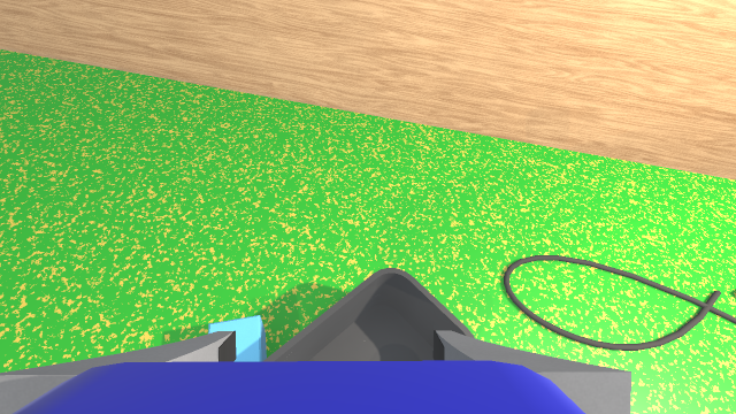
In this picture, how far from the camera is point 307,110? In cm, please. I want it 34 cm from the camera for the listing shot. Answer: The depth is 45.6 cm.
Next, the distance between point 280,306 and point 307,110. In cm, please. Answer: About 26.9 cm apart.
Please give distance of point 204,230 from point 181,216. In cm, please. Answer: Straight line: 2.9 cm.
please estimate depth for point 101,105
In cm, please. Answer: It's roughly 42.2 cm from the lens.
